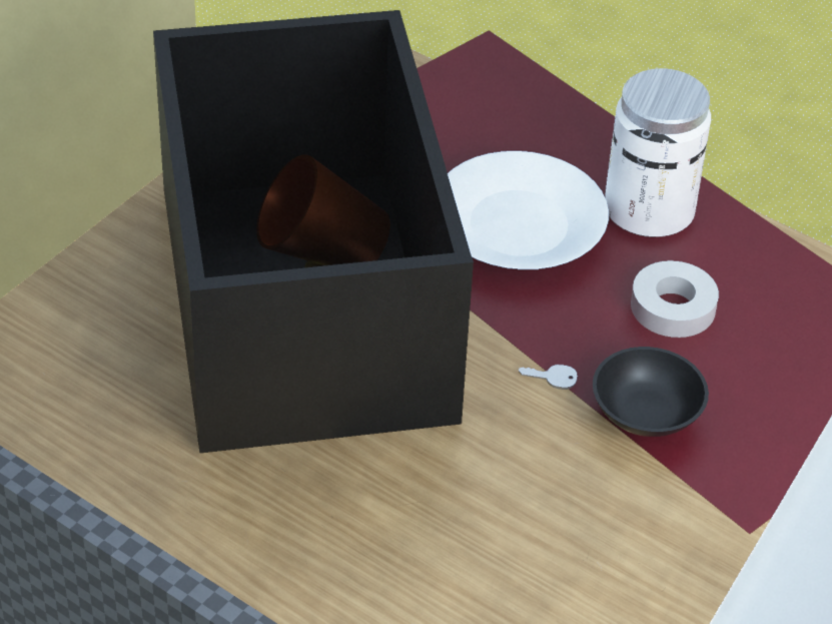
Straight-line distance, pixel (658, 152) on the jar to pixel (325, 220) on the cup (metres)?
approximately 0.28 meters
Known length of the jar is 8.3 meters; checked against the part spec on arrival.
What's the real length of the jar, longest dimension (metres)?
About 0.14 meters, going by the photo. Is 8.3 meters a typo?
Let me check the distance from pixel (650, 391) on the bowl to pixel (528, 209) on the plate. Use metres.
approximately 0.22 meters
